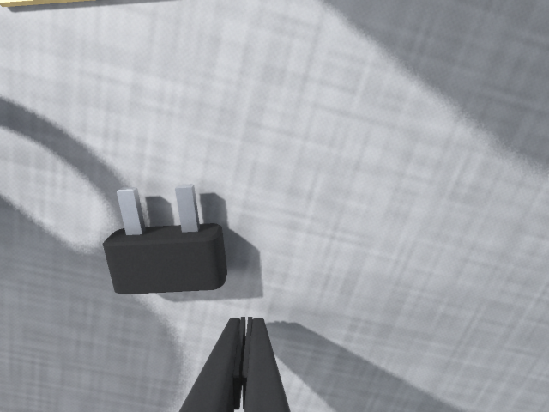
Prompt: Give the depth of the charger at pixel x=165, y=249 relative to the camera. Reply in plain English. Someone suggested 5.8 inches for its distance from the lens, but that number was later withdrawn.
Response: The camera is separated from the charger at pixel x=165, y=249 by 4.9 inches.

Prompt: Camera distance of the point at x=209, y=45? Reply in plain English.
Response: Relative to the camera, the point at x=209, y=45 sits at a depth of 4.6 inches.

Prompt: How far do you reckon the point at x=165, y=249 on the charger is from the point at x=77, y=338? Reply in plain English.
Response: The straight-line distance between the point at x=165, y=249 on the charger and the point at x=77, y=338 is 3.1 inches.

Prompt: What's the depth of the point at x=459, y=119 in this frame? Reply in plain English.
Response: In camera coordinates, the point at x=459, y=119 has a depth of 4.9 inches.

